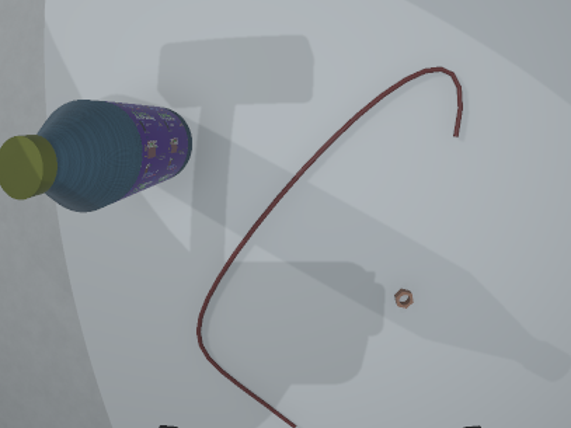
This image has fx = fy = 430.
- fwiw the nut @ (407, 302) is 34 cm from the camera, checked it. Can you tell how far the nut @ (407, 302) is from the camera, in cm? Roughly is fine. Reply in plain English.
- The camera is separated from the nut @ (407, 302) by 34 cm.
